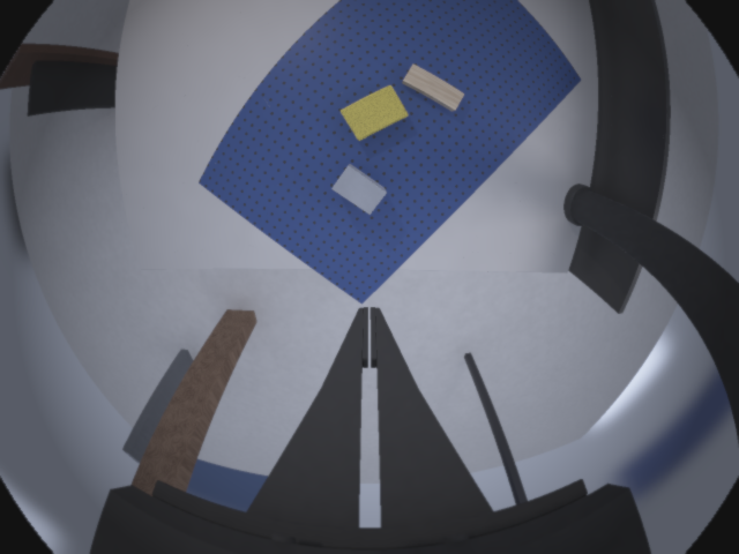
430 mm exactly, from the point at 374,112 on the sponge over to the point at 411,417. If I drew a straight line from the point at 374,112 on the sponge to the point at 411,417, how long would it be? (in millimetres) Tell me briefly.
You said it's 430 mm.
